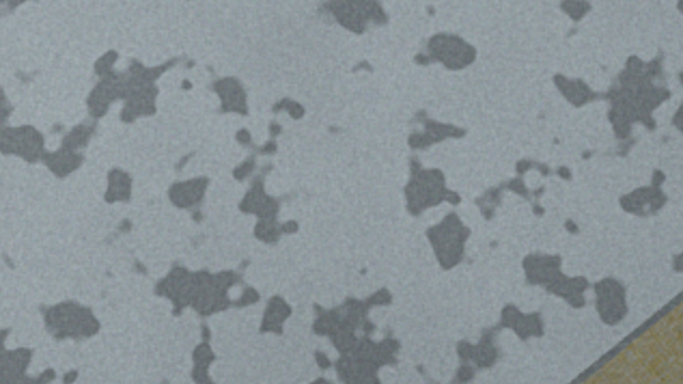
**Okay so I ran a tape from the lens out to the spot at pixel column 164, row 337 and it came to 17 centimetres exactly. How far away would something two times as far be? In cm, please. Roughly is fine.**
34 centimetres

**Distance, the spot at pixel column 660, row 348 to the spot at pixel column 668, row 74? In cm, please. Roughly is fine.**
85 centimetres

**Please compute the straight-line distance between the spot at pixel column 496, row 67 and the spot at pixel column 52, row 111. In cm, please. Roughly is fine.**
9 centimetres

